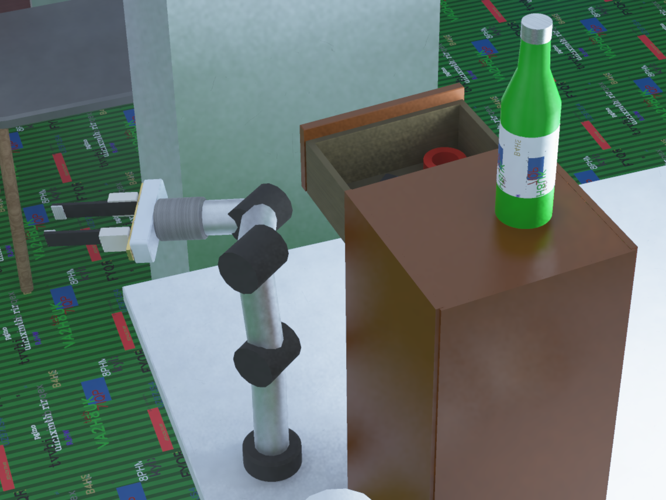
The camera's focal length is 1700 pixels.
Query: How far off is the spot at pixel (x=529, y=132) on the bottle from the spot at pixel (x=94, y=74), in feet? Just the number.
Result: 6.5
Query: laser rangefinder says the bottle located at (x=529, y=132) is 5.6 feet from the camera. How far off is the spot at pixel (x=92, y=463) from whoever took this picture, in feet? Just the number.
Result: 10.9
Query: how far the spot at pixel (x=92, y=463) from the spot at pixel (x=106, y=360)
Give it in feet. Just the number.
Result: 1
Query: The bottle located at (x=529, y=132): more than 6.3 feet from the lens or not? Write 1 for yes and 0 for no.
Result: 0
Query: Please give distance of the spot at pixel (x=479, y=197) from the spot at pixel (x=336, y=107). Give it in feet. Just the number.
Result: 4.1
